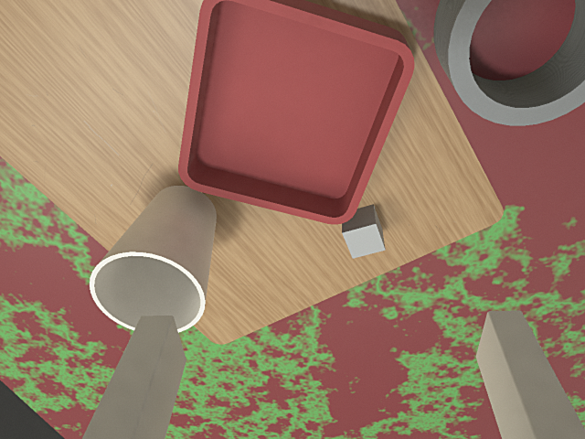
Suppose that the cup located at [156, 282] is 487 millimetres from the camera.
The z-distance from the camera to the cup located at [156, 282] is 487 millimetres.
